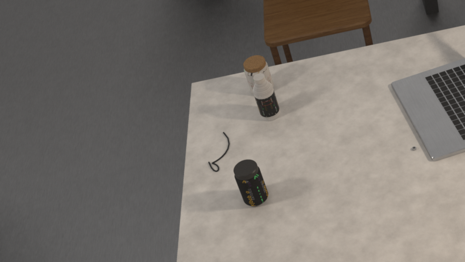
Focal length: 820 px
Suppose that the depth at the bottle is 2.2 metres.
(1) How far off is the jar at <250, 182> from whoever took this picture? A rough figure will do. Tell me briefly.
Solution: The jar at <250, 182> is at a depth of 2 metres.
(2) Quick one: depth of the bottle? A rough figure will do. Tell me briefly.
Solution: Relative to the camera, the bottle sits at a depth of 2.2 metres.
